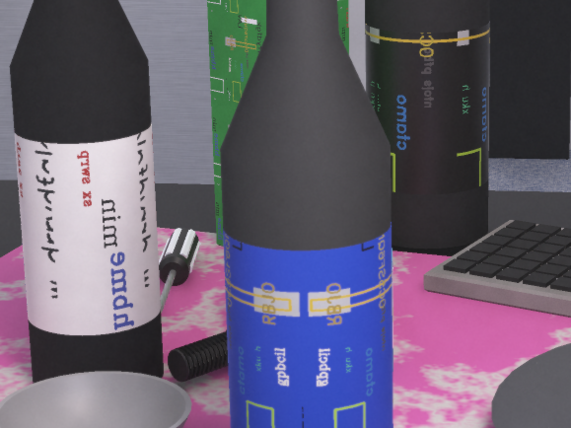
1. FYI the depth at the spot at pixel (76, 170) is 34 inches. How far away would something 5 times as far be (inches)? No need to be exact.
170
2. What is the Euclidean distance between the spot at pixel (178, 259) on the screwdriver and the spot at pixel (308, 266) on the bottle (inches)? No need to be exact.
15
